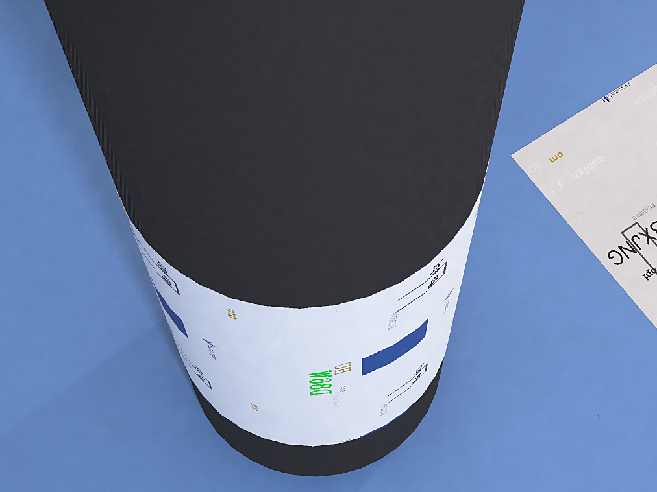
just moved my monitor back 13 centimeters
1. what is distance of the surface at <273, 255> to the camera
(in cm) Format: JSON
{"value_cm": 23.5}
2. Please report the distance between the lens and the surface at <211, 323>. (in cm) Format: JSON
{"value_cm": 28.4}
